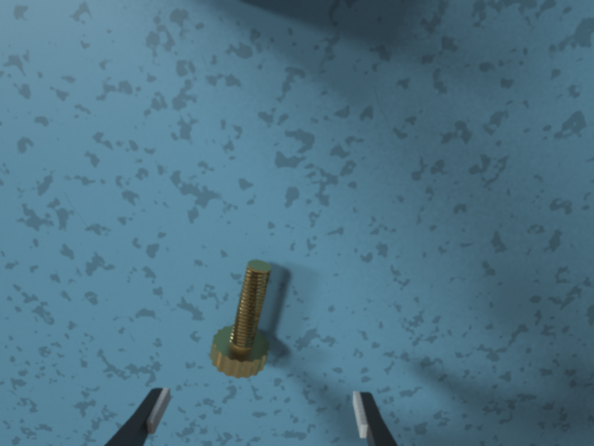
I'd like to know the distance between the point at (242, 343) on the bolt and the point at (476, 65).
0.163 metres
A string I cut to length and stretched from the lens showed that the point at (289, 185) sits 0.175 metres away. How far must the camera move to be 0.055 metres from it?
0.12 metres
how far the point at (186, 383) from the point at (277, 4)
0.198 metres
